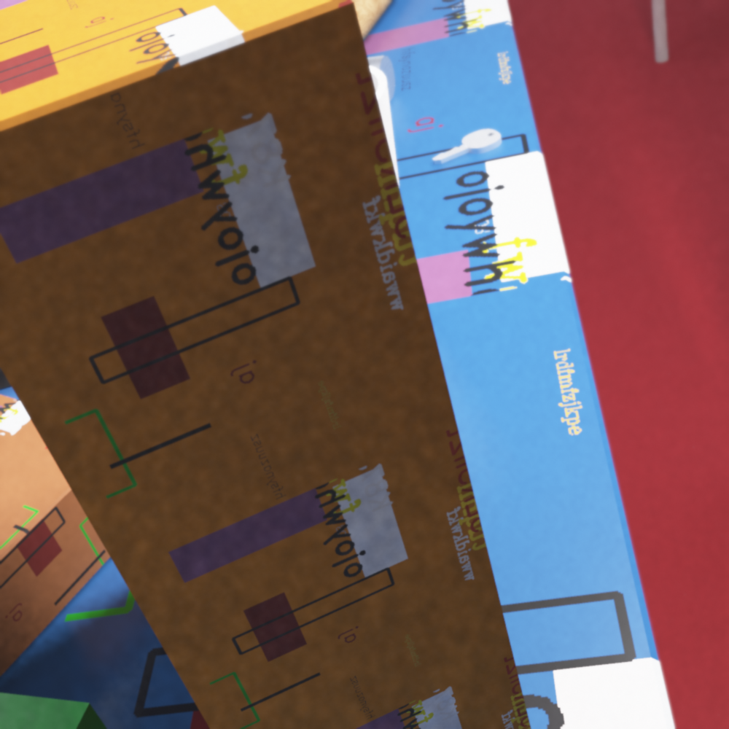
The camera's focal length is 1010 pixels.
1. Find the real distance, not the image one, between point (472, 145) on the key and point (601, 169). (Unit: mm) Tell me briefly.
Estimated: 1566 mm.
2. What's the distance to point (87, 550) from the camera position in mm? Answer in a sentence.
It's roughly 352 mm from the lens.
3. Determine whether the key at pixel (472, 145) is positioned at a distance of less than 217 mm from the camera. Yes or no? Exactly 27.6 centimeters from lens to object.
No.
